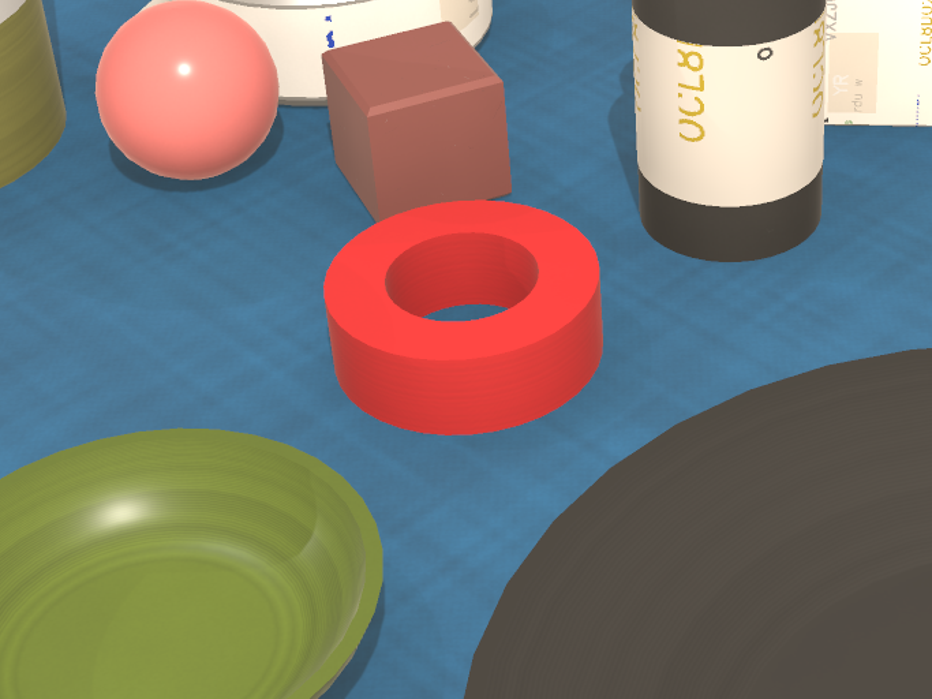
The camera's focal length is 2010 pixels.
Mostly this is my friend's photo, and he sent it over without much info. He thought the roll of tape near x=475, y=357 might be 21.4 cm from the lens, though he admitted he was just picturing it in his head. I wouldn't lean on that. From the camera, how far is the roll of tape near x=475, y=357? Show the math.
Real size: about 5.5 cm
Edge pixels: (329, 332), (601, 302)
Apparent size = sqrt((601 - 329)^2 + (332 - 302)^2) = 274 px
Distance = focal length * real size / apparent size = 2010 * 5.5 / 274 = 40.3 cm
